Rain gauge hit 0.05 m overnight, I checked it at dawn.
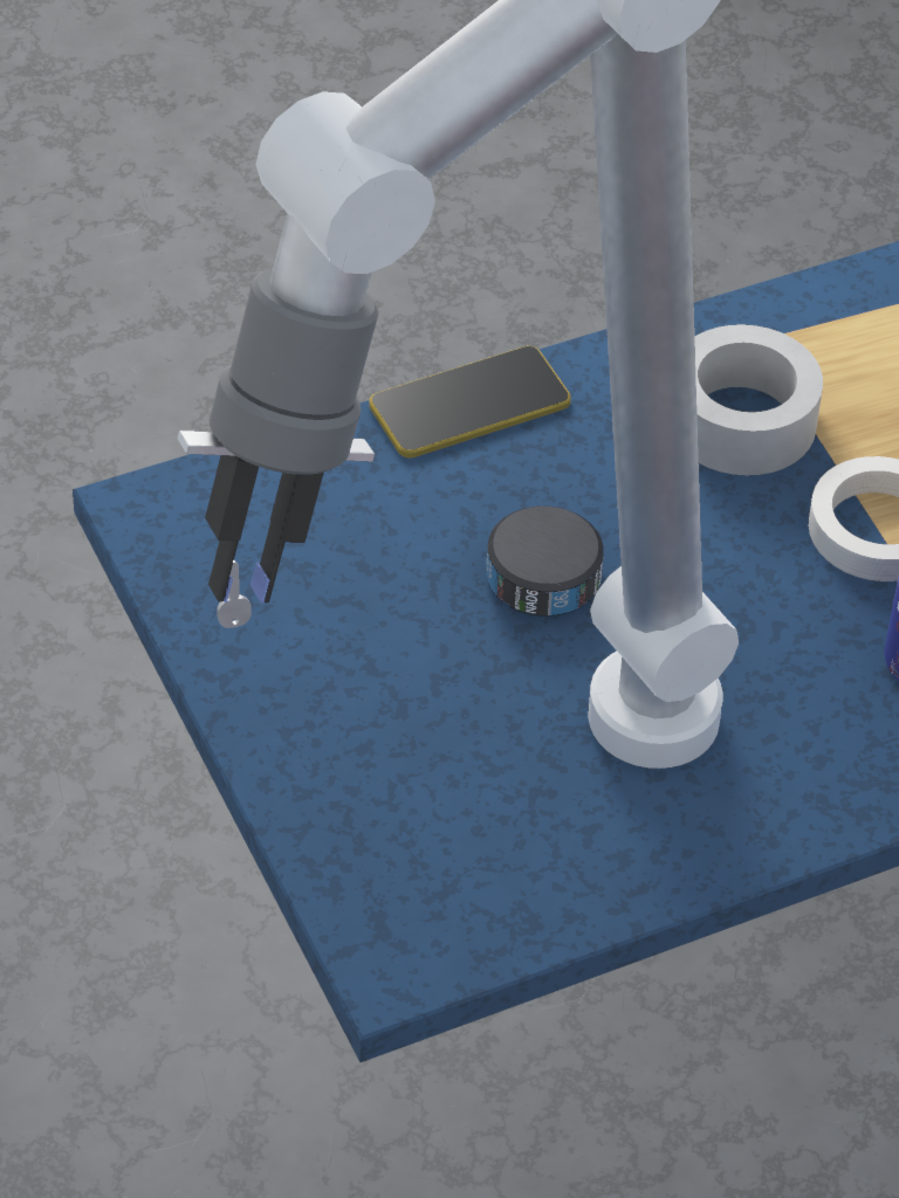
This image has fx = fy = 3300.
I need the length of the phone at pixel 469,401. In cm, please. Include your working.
Distance from the camera: about 254.2 cm
Endpoints: (383, 428), (555, 373)
Size in the image = sqrt((555 - 383)^2 + (428 - 373)^2) = 181 px
Actual size = distance from the camera * size in the image / focal length = 254.2 * 181 / 3300 = 13.9 cm
